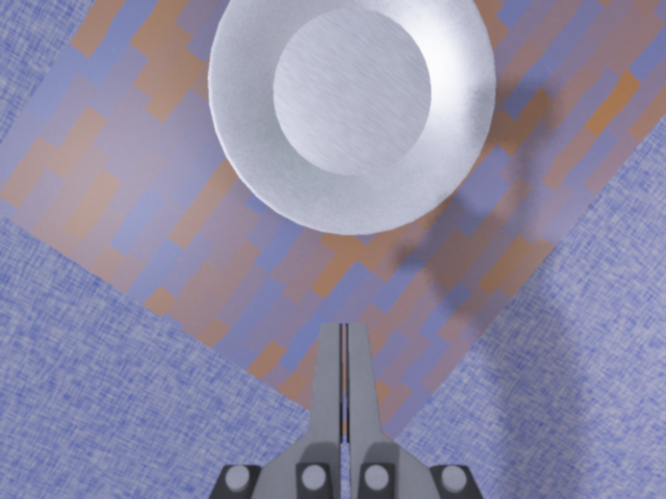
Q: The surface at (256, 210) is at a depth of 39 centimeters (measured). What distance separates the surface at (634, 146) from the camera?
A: approximately 41.4 centimeters
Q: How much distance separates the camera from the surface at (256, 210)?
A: 39 centimeters
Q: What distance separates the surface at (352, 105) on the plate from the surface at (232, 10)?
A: approximately 11.4 centimeters
